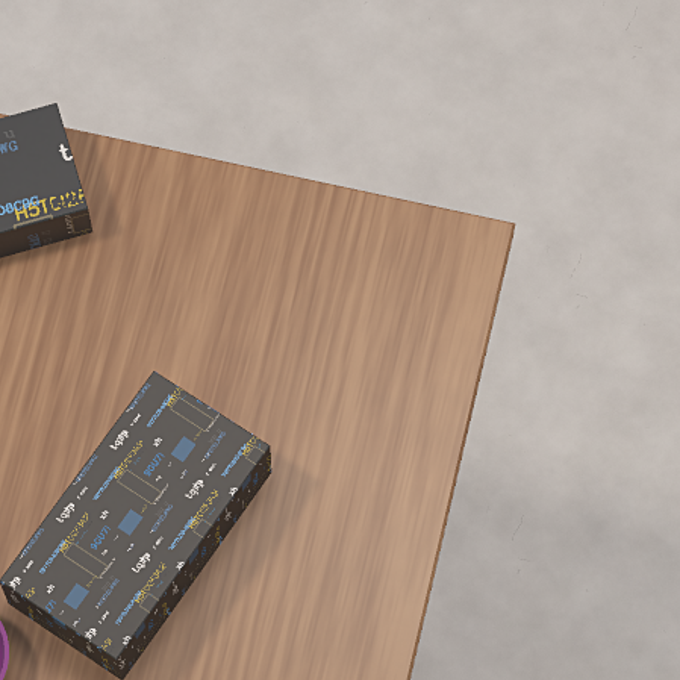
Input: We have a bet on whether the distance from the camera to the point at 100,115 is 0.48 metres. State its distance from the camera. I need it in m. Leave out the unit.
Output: 2.89
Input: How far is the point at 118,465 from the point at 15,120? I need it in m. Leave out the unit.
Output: 0.27
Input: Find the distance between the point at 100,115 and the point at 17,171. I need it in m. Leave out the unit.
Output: 1.06
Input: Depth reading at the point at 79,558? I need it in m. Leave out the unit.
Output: 1.73
